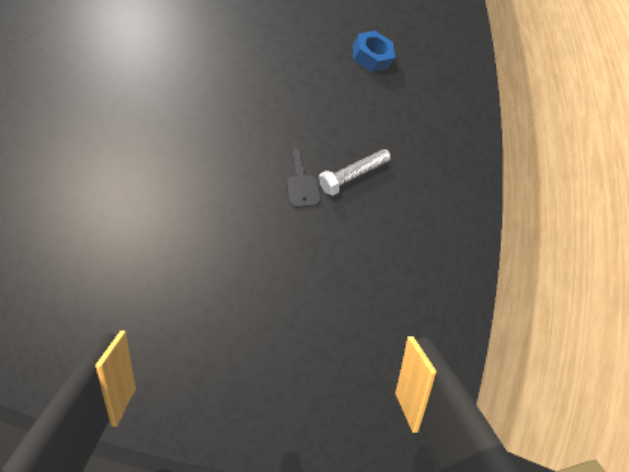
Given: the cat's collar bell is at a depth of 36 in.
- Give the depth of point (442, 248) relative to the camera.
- 13.6 in
